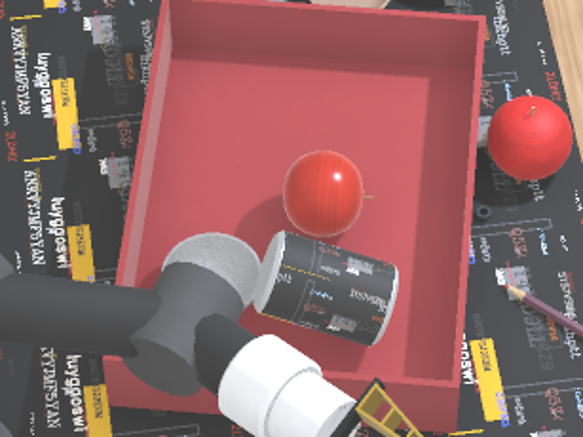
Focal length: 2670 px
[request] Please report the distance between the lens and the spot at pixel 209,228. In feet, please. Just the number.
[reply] 7.9
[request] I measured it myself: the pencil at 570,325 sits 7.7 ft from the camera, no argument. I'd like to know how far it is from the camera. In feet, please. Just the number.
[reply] 7.7
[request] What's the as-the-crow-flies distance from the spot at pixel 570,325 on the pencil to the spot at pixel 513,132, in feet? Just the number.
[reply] 0.6
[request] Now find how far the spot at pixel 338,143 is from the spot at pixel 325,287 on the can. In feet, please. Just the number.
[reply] 0.8
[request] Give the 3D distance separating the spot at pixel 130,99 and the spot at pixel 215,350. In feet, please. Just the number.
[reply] 1.7
